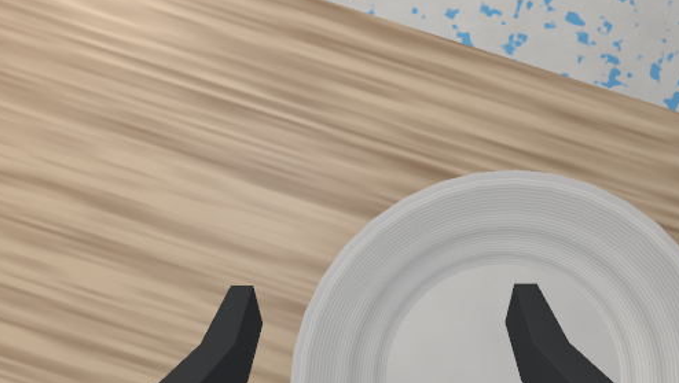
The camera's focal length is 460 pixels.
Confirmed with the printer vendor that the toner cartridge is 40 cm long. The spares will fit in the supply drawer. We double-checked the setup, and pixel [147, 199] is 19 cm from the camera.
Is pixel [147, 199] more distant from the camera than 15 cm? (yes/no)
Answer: yes
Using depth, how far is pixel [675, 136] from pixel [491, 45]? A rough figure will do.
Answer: 8 cm
